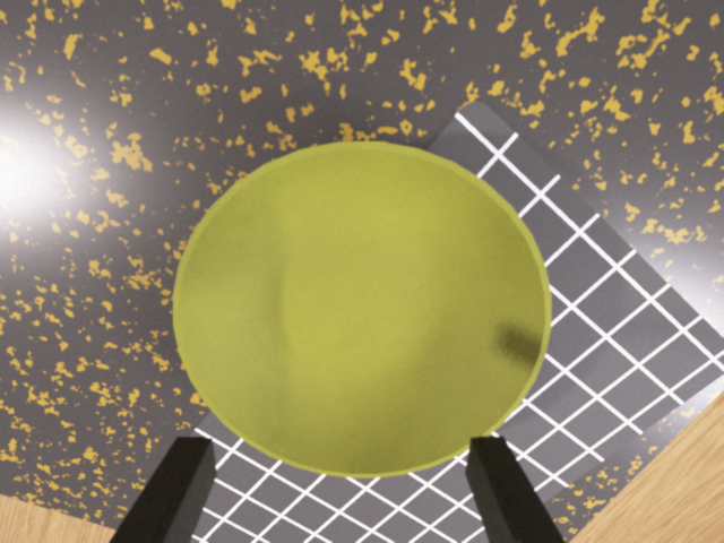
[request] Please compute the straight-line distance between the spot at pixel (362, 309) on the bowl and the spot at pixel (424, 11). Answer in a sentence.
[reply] It comes to 0.143 metres.
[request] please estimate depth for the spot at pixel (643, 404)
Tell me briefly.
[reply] Around 0.222 metres.
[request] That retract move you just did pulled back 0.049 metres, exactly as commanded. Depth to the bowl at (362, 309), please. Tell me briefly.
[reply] Estimated at 0.198 metres.
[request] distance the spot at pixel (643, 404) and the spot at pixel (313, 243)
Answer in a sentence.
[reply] I get 0.226 metres.
